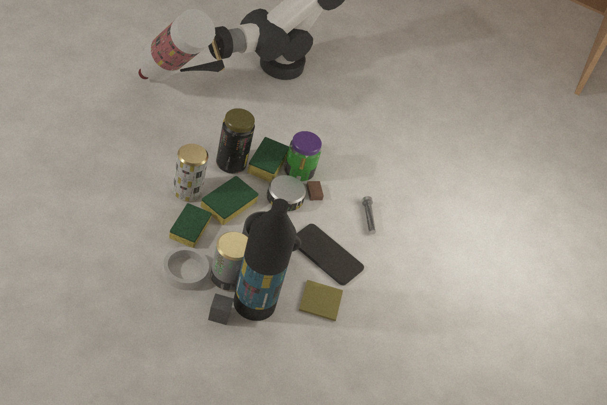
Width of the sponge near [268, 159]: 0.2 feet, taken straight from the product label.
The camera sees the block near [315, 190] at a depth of 6.5 feet.
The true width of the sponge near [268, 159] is 0.2 feet.
